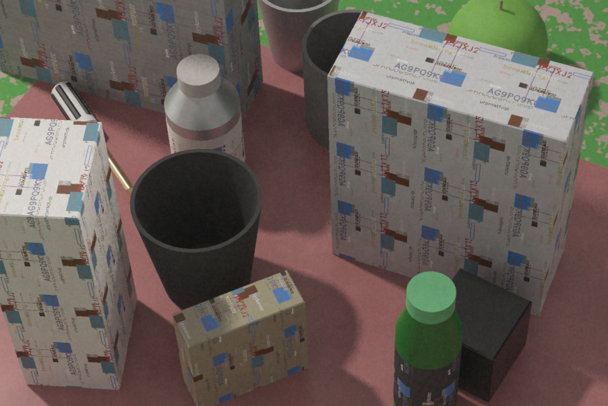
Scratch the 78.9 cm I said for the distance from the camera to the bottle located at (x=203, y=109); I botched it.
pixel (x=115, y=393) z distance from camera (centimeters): 104.8
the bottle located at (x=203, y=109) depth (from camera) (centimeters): 108.7
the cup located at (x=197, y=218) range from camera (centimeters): 110.3
